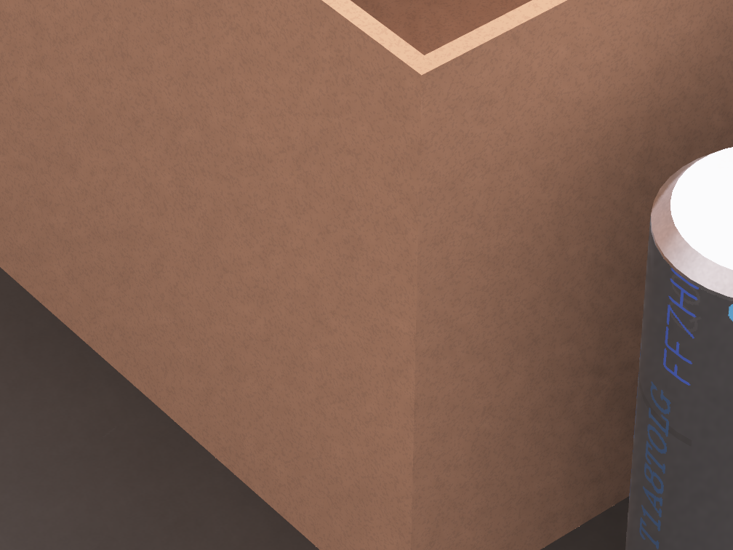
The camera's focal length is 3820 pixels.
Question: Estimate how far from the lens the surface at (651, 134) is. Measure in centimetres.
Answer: It's roughly 87cm from the lens.

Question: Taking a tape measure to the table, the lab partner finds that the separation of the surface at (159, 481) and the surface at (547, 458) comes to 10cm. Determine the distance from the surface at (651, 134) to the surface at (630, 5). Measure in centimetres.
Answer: Straight line: 4cm.

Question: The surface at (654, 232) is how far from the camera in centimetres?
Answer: It's 81cm away.

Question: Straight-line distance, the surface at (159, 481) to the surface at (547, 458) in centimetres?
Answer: According to the information above, 10cm.

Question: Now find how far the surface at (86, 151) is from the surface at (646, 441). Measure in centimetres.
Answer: Straight line: 17cm.

